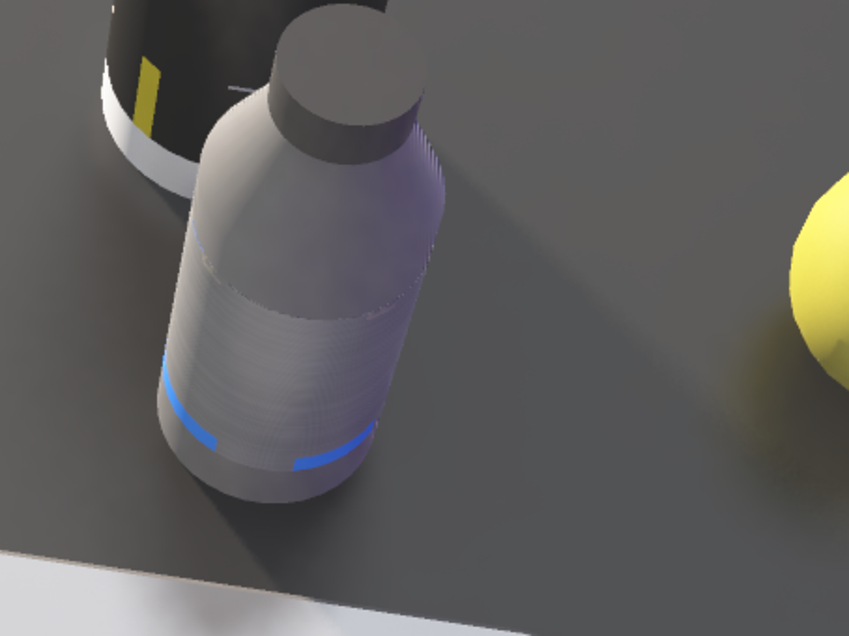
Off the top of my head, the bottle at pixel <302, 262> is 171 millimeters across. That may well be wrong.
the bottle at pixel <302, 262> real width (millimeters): 50
